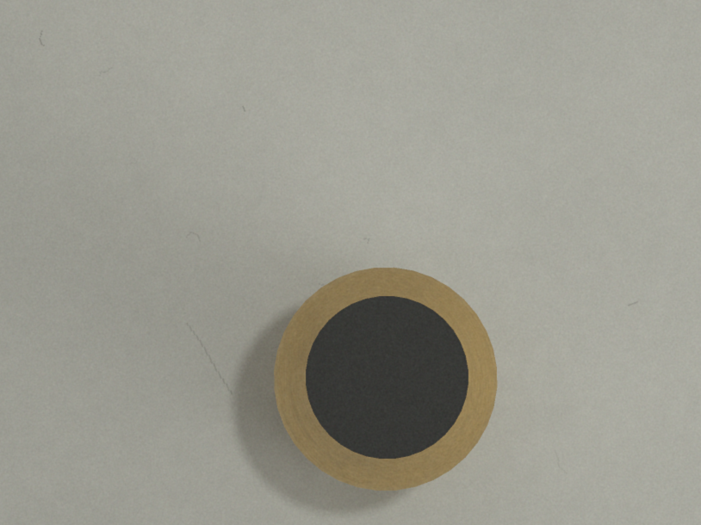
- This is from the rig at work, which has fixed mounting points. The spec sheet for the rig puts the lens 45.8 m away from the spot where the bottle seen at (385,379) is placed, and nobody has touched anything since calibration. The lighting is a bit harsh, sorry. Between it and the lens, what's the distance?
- Roughly 45.8 cm. The 45.8 m figure must have the wrong number or unit.
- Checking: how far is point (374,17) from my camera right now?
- 58 cm
